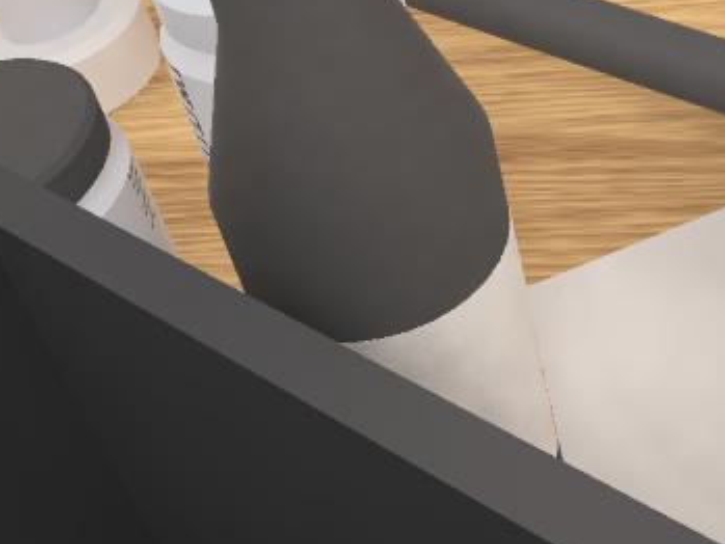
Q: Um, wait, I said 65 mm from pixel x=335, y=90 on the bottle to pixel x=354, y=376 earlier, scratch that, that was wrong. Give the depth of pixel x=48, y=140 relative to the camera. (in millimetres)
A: 357 mm
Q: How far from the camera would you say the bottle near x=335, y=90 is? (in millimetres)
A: 257 mm
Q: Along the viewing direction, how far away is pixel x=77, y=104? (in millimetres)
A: 365 mm
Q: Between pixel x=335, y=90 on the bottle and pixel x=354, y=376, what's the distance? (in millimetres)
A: 70 mm
